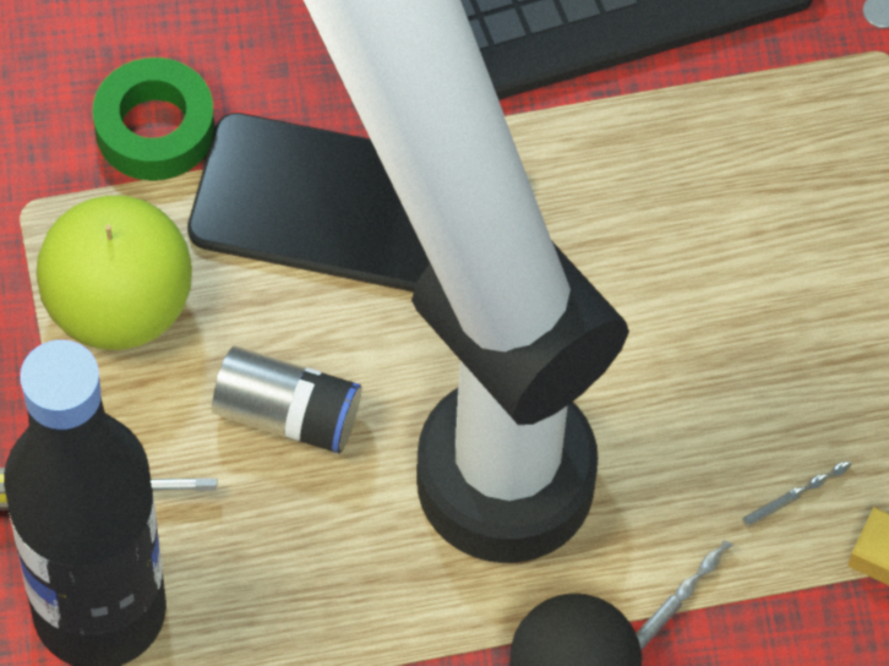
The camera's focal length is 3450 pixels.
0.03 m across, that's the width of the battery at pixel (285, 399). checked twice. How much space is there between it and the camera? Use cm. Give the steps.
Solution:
Physical size ≈ 3.0 cm (from the question)
Endpoints: (275, 433), (296, 365)
Size in the image = sqrt((296 - 275)^2 + (433 - 365)^2) = 71 px
Distance = focal length * physical size / size in the image = 3450 * 3.0 / 71 = 145.8 cm
